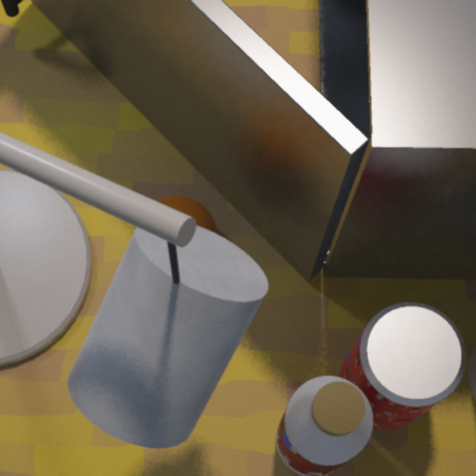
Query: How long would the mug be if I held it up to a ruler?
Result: 0.114 m.
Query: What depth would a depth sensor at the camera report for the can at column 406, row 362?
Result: 0.616 m.
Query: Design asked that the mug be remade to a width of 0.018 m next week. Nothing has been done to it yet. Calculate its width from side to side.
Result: 0.068 m.
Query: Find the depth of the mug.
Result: 0.466 m.
